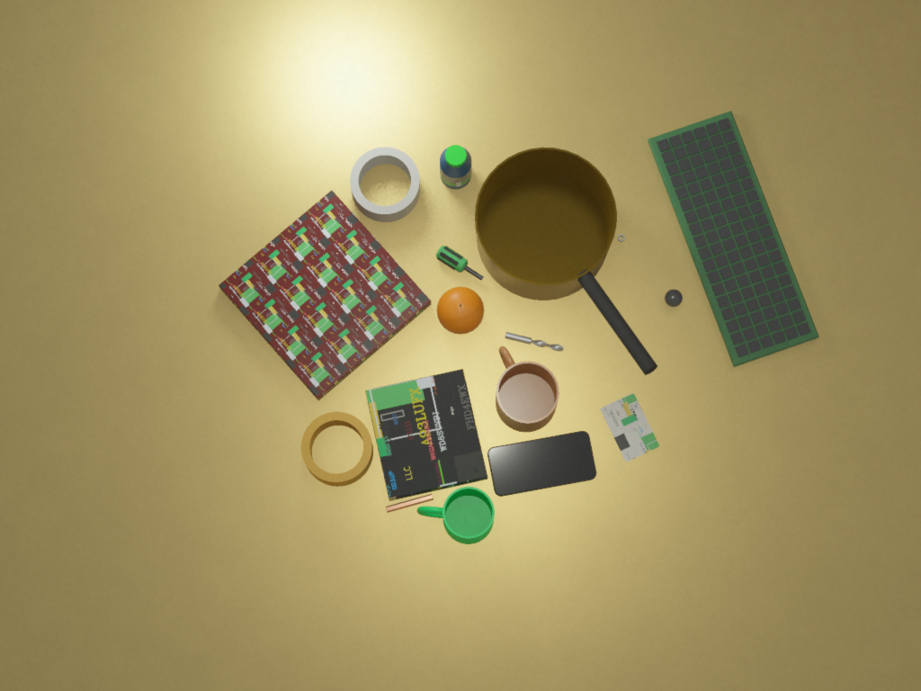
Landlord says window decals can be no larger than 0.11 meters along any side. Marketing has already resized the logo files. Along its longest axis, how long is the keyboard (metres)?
Around 0.36 meters
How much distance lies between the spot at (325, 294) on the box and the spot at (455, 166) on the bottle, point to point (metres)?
Around 0.26 meters
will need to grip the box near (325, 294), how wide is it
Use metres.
Around 0.22 meters
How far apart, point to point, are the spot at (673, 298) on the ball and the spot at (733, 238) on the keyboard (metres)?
Around 0.13 meters
